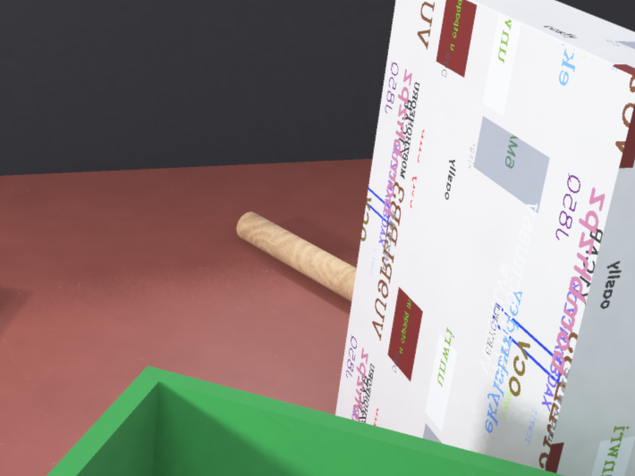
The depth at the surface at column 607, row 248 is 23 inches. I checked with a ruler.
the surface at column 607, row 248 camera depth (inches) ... 23
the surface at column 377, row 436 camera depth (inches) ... 20
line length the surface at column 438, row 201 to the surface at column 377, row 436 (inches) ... 11
